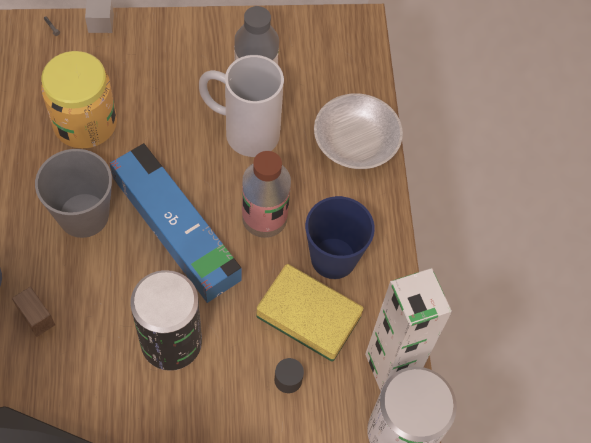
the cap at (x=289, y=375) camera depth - 1.038m
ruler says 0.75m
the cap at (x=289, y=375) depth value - 0.75m
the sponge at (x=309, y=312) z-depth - 0.775m
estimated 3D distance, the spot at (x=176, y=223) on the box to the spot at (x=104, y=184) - 0.067m
